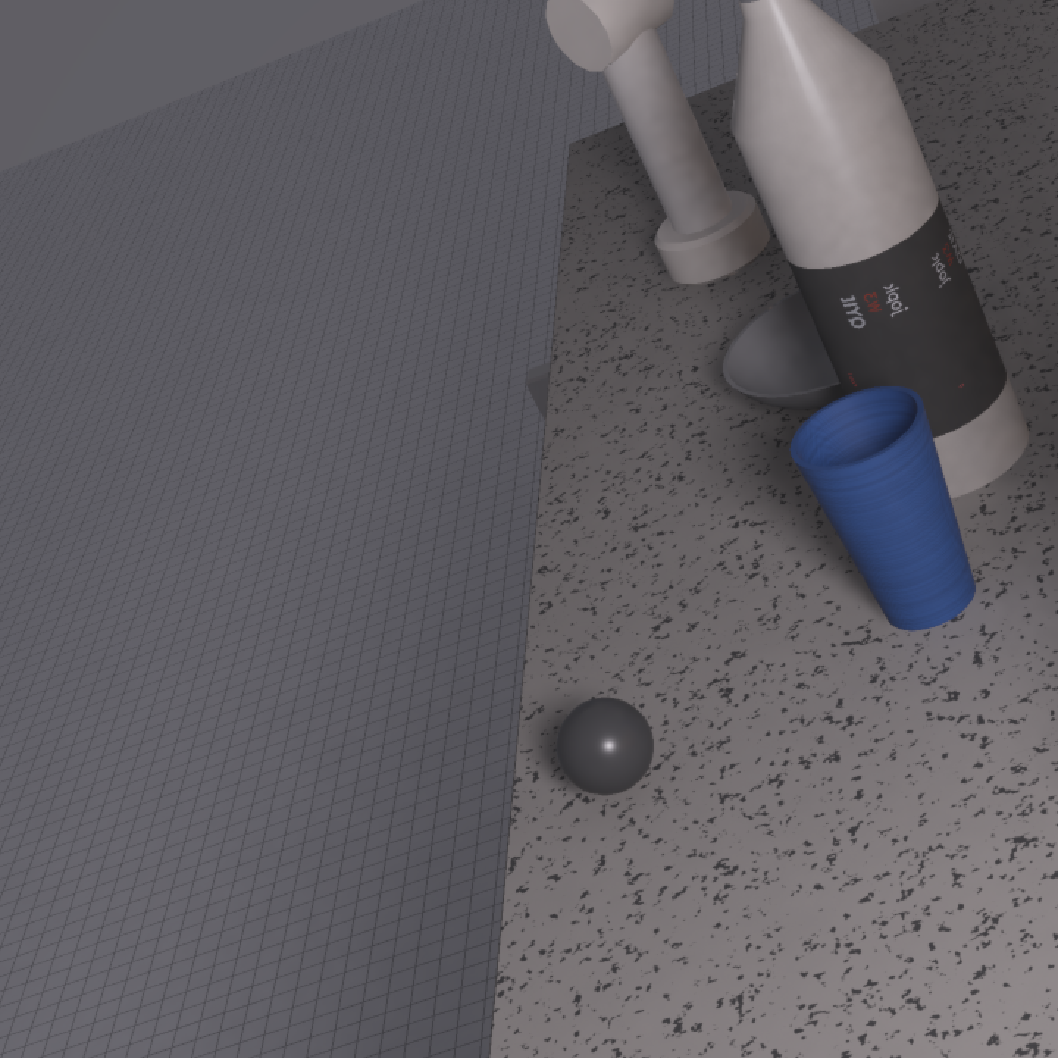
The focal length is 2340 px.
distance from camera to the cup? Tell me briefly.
The cup sits 1.155 metres from the camera.
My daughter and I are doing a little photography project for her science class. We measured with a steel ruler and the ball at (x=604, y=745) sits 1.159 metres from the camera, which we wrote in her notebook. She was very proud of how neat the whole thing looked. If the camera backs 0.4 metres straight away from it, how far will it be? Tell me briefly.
That would be 1.559 metres.
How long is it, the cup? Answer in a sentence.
The overall length of the cup works out to 0.126 metres.
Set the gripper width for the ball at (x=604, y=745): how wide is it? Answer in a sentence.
The width across the ball at (x=604, y=745) works out to 0.047 metres.
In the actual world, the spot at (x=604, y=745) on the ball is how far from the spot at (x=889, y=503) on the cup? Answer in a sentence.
Taking depth into account, the spot at (x=604, y=745) on the ball and the spot at (x=889, y=503) on the cup are 0.185 metres apart.
